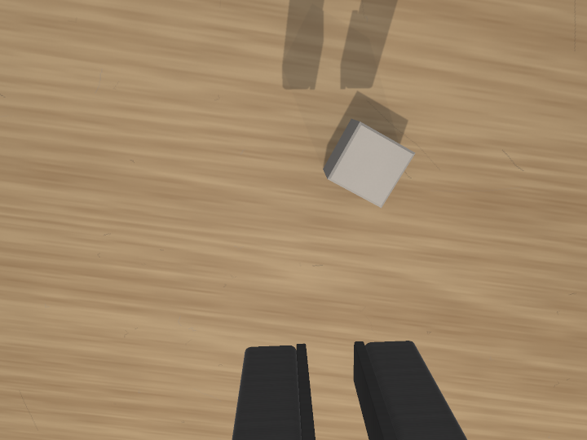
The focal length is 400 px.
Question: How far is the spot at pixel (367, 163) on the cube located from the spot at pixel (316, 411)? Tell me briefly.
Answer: About 191 millimetres apart.

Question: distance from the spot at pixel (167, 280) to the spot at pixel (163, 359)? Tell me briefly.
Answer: It comes to 61 millimetres.

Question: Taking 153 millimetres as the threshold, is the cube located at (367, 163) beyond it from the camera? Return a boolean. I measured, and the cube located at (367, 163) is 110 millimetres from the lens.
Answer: False.

